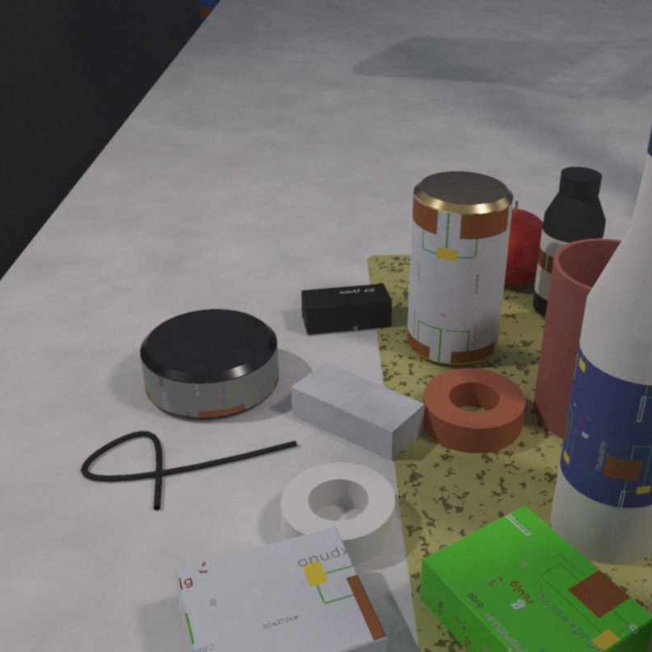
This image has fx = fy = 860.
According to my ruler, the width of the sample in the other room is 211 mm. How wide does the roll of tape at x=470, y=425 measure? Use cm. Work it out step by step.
Depth: about 52.8 cm
Edges: (424, 410), (523, 410)
Apparent size = 523 - 424 = 99 px
True size = depth * apparent size / focal length = 52.8 * 99 / 860 = 6.1 cm
